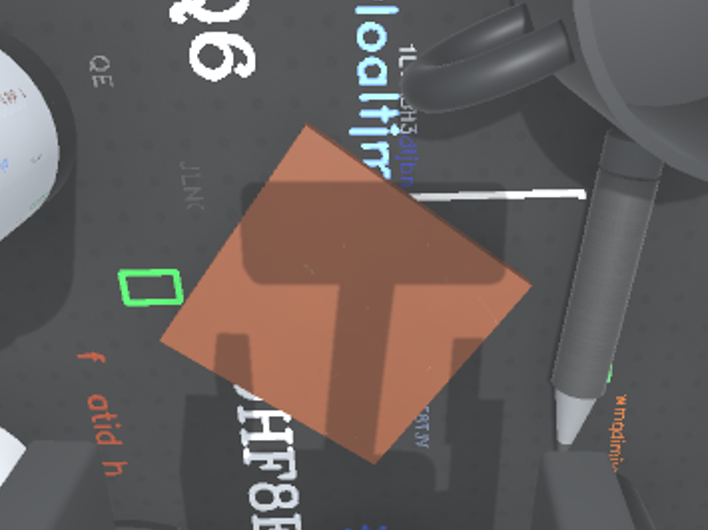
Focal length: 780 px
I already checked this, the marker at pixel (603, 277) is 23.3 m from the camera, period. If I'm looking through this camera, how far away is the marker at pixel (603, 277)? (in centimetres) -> 23.3 m can't be right. It looks like about 23.3 centimetres.
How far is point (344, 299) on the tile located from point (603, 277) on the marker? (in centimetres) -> 8.2 centimetres
